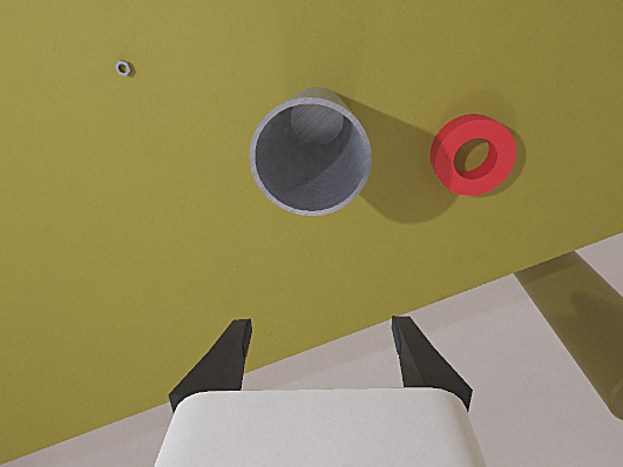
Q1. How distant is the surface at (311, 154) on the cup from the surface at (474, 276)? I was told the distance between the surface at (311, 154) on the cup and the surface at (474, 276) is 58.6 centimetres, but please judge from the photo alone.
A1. 19.2 centimetres

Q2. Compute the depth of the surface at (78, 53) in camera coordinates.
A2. 29.4 centimetres

